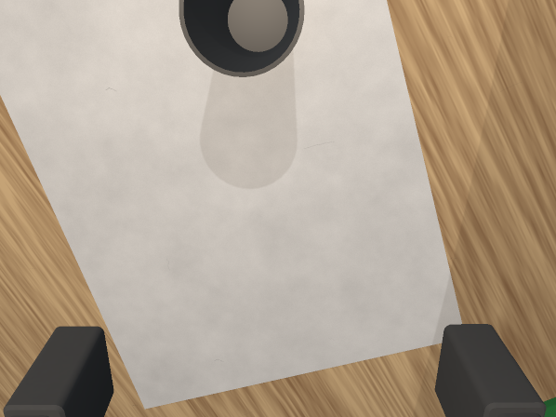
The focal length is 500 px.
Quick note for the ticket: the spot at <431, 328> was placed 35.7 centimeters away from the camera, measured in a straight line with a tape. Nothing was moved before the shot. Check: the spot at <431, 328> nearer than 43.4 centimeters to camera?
Yep
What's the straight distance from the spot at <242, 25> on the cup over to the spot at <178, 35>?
4.1 centimeters
